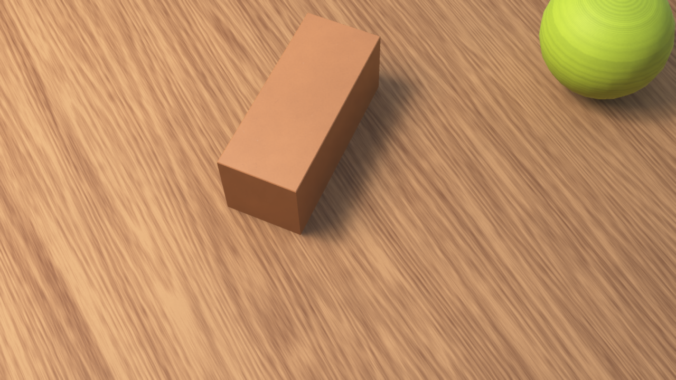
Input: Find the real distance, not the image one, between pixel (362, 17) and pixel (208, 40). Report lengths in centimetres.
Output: Estimated: 9.6 centimeters.
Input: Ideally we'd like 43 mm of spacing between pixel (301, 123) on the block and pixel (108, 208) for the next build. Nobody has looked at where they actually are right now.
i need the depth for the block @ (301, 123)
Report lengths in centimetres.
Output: It's 46.1 centimeters away.
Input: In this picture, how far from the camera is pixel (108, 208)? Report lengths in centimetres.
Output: 48.9 centimeters.
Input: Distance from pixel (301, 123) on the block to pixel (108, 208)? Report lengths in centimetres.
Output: Around 11.9 centimeters.
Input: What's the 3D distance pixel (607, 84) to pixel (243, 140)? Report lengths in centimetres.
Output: Estimated: 19.8 centimeters.
